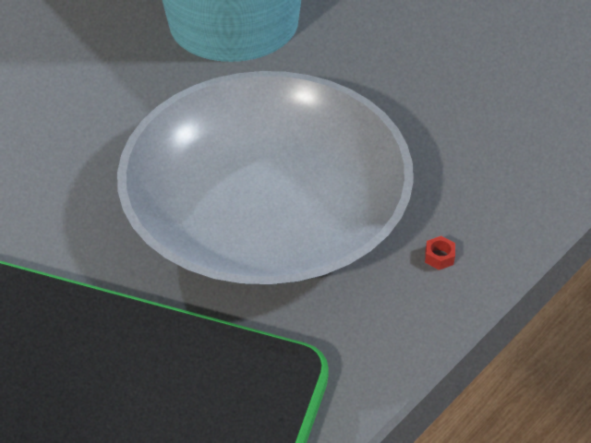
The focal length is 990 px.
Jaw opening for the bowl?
roughly 100 millimetres
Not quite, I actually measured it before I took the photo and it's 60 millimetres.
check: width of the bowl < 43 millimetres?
no
